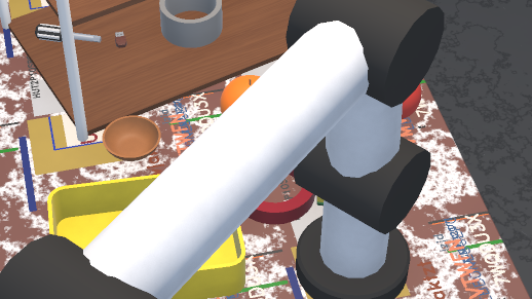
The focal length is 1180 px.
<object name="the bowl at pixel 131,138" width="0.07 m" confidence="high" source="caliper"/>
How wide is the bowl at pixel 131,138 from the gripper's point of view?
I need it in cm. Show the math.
Physical size ≈ 7.0 cm (given)
So the width is 7.0 cm.
